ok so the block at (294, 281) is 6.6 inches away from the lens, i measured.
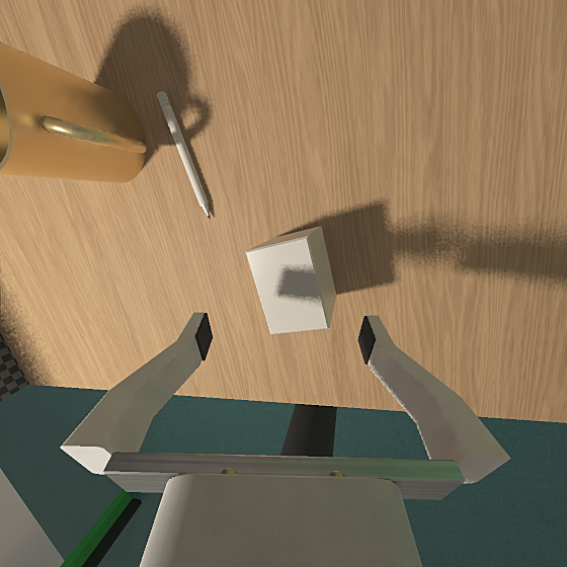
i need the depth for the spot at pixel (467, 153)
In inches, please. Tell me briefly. The spot at pixel (467, 153) sits 6.8 inches from the camera.
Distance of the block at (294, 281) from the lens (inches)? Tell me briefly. The depth of the block at (294, 281) is 6.6 inches.
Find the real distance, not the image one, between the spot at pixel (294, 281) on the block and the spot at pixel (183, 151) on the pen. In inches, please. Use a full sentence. Measured in 3D, the distance from the spot at pixel (294, 281) on the block to the spot at pixel (183, 151) on the pen is 6.5 inches.
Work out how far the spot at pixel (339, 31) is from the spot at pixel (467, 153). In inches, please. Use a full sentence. The Euclidean distance from the spot at pixel (339, 31) to the spot at pixel (467, 153) measures 5 inches.
